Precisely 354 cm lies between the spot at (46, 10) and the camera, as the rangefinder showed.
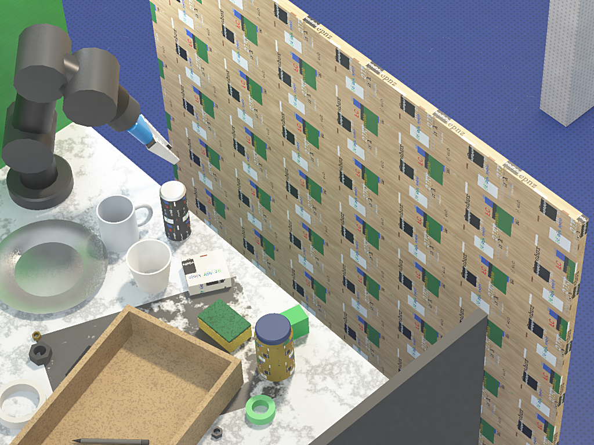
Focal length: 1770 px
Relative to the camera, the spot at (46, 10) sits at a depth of 354 cm.
